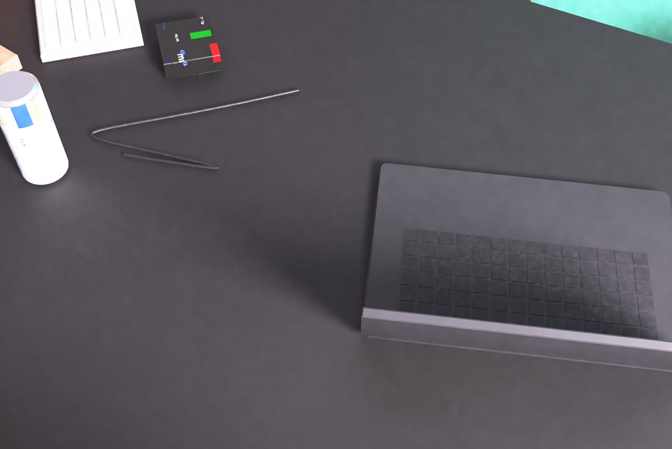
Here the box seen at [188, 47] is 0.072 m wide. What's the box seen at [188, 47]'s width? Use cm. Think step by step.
True span = 7.2 cm (your figure)
There's nothing to calculate: the width is 7.2 cm.
